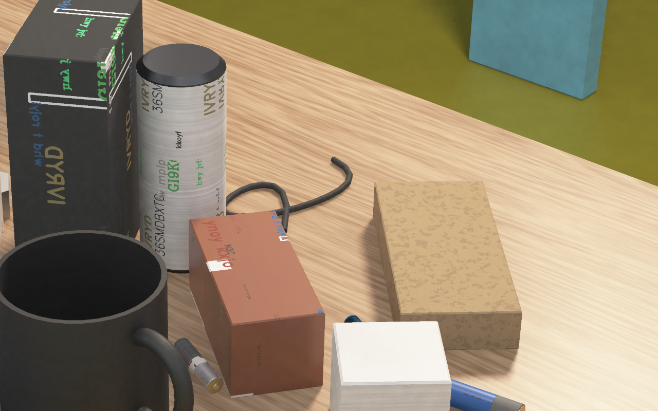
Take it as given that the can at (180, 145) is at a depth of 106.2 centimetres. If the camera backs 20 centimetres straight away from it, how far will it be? 126.2 centimetres
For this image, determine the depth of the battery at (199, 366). ~101 centimetres
